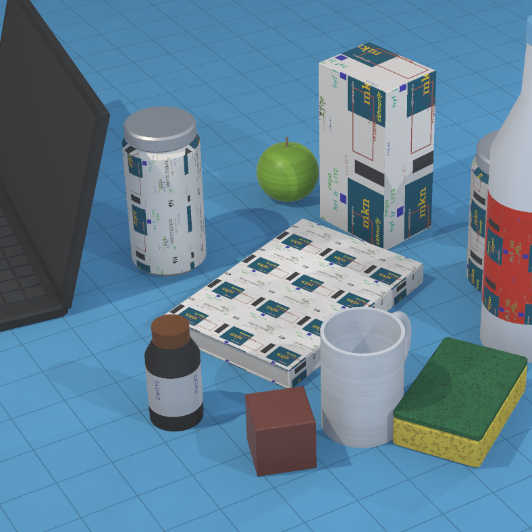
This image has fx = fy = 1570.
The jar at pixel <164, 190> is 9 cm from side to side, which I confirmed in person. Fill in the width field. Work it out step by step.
True size = 9.0 cm, as given
So the width is 9.0 cm.
